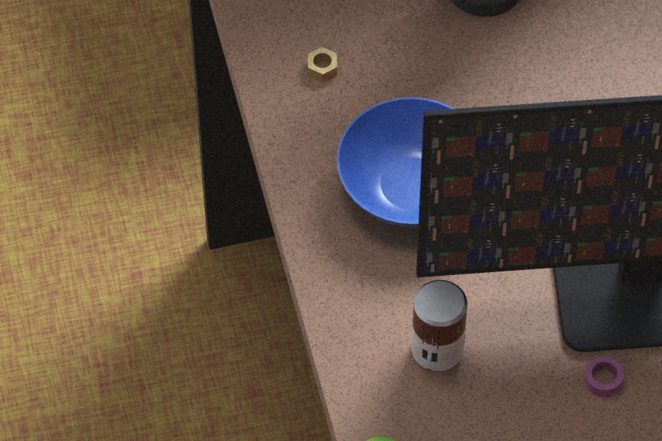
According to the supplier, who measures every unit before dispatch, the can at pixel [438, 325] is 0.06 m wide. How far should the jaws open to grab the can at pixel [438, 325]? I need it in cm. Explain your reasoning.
Actual span = 6.0 cm (as stated)
No estimate is needed, so the answer is 6.0 cm.
